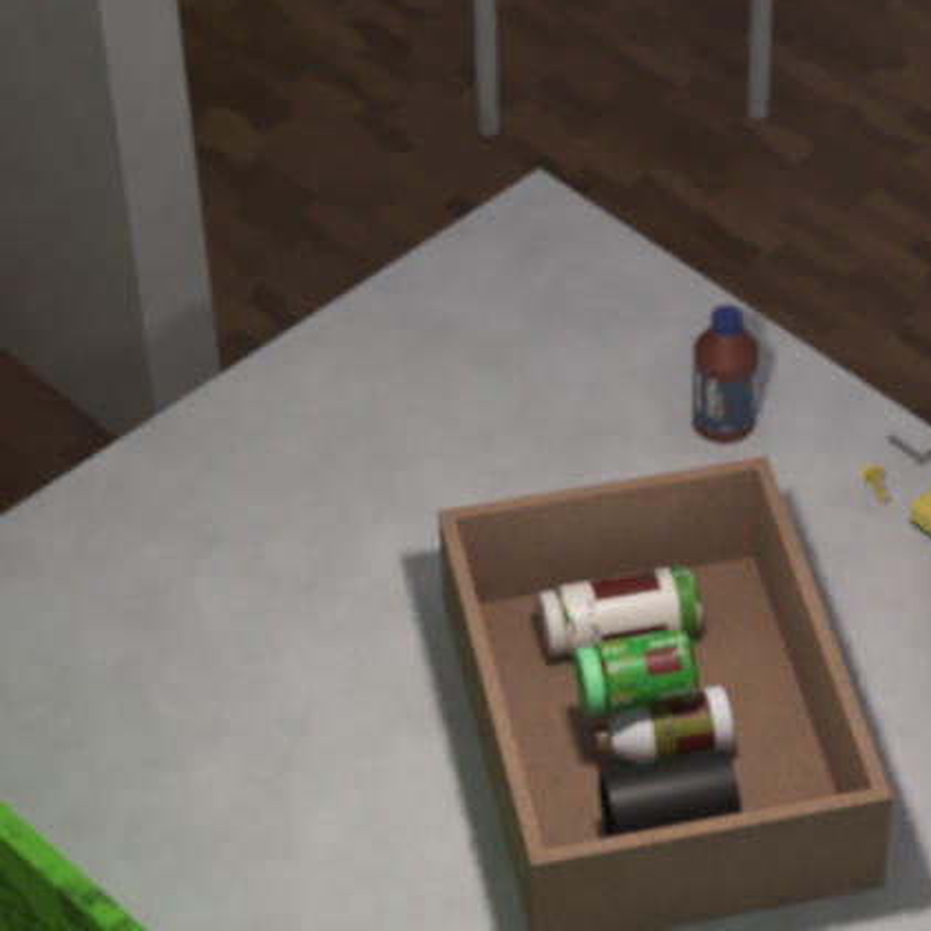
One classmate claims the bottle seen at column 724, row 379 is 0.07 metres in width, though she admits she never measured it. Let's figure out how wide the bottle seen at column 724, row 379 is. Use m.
0.06 metres

